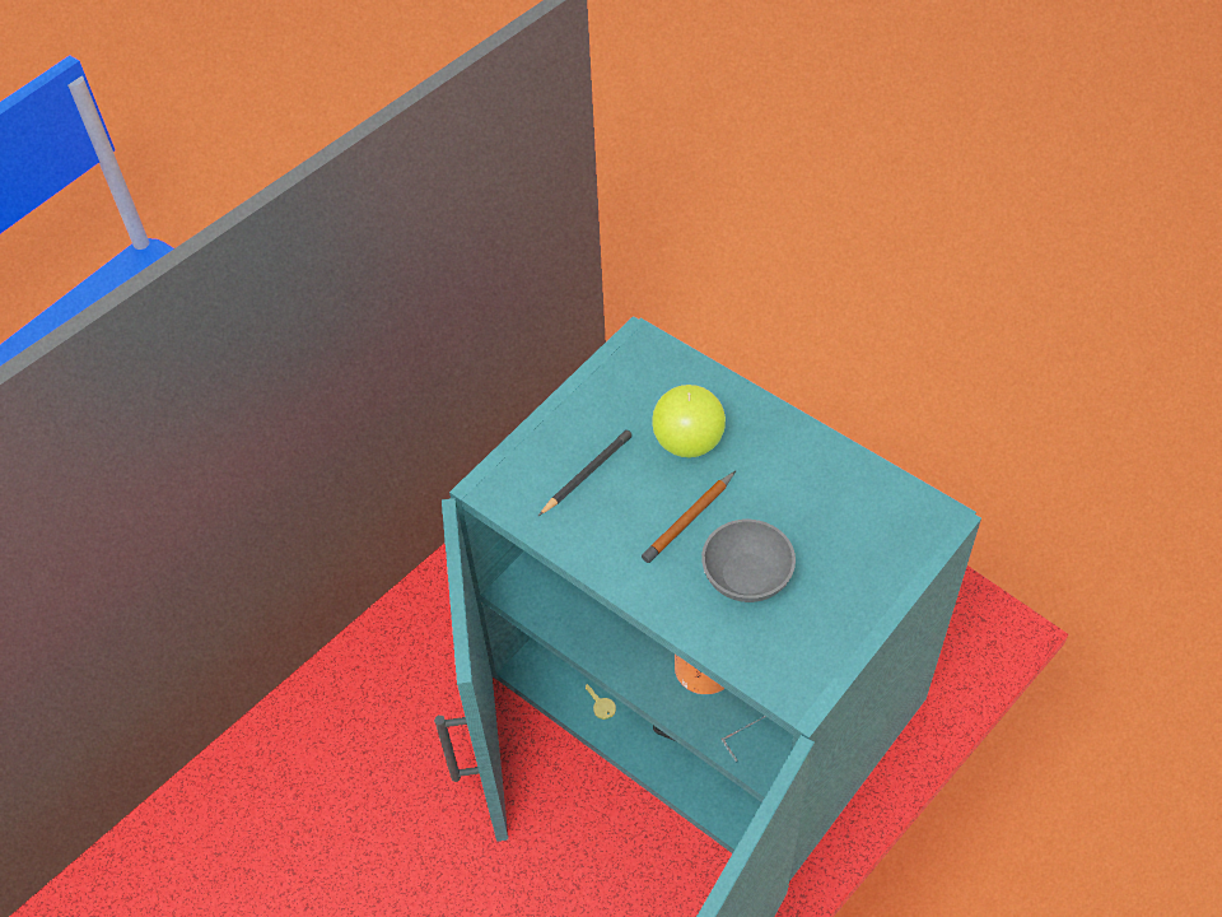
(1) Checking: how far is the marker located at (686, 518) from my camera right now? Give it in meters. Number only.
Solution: 1.45
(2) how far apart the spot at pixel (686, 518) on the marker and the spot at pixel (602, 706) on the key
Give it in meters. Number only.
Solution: 0.39
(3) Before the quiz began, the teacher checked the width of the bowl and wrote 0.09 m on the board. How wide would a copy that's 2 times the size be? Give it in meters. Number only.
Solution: 0.18
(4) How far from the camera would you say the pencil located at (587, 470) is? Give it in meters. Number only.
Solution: 1.51
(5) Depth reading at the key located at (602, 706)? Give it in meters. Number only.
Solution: 1.77
